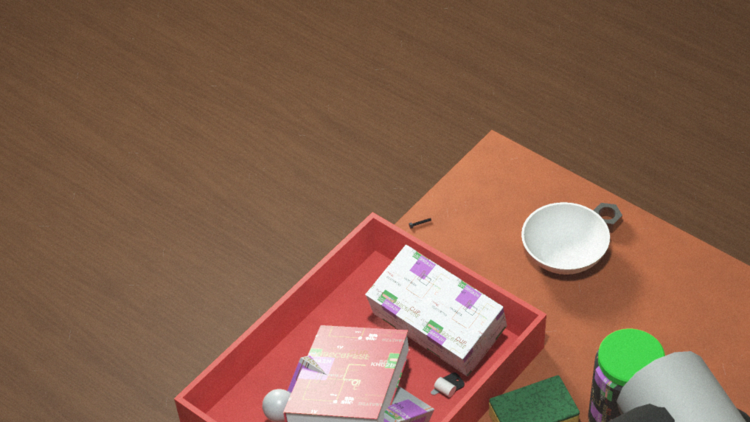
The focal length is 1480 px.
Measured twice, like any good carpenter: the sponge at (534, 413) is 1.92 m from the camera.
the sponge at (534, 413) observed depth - 1.92 m
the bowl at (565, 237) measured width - 0.12 m
